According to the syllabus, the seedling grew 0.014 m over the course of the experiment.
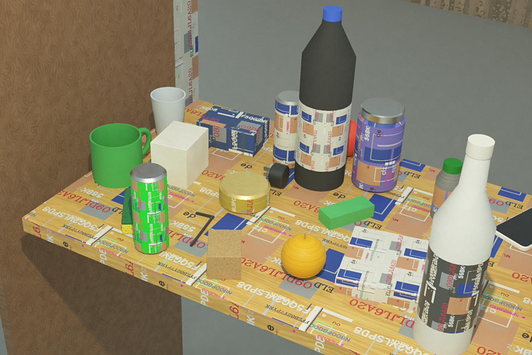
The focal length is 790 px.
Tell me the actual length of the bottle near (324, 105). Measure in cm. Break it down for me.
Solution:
Distance ≈ 129.6 cm
Opposite edges: (316, 190), (333, 5)
Size in pixels = sqrt((333 - 316)^2 + (190 - 5)^2) = 186 px
Physical size = distance * size in pixels / focal length = 129.6 * 186 / 790 = 30.5 cm
